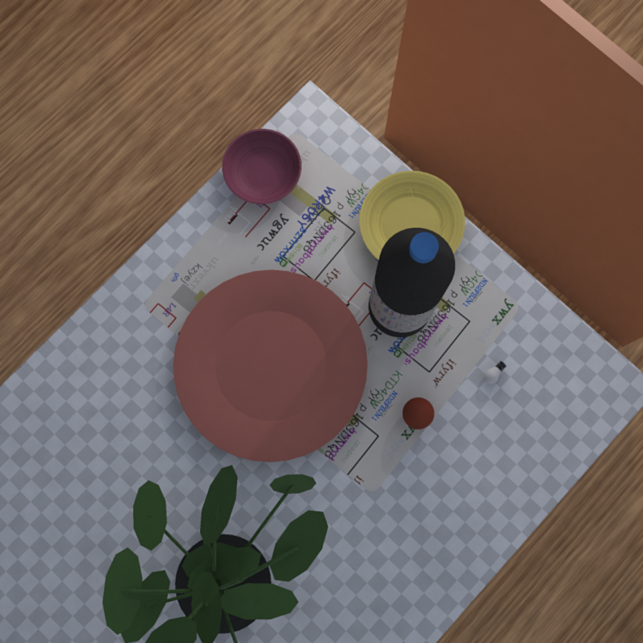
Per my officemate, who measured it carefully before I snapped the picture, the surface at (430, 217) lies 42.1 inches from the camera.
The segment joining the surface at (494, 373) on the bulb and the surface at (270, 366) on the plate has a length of 9.7 inches.
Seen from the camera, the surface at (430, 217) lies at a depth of 42.1 inches.
